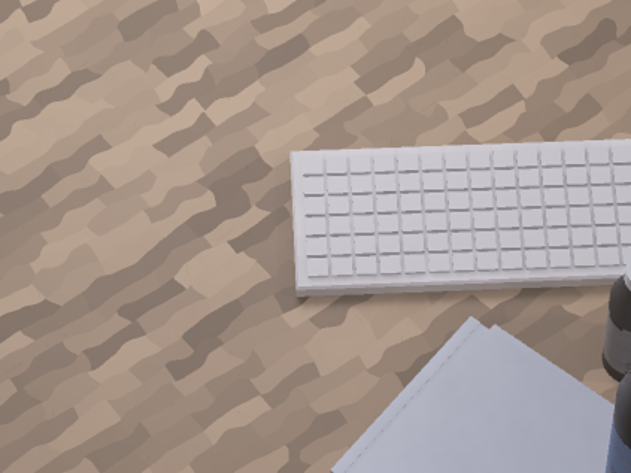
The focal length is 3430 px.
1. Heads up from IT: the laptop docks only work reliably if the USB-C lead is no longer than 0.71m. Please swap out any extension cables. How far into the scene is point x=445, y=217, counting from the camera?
2.71m
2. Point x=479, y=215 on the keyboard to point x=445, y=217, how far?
0.03m
